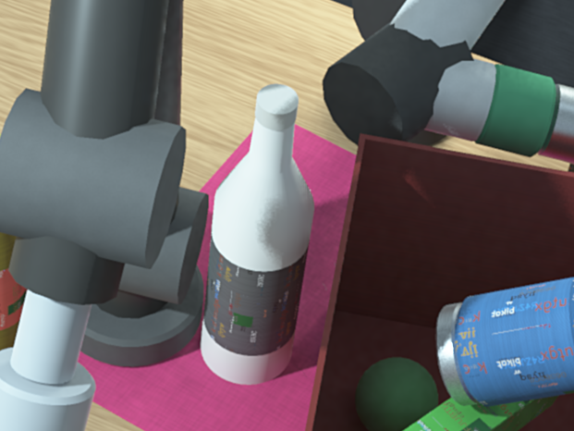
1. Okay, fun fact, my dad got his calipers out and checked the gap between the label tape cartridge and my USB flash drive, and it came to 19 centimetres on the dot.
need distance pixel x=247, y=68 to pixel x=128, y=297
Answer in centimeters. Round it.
35 centimetres
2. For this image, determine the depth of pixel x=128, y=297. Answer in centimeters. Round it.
157 centimetres
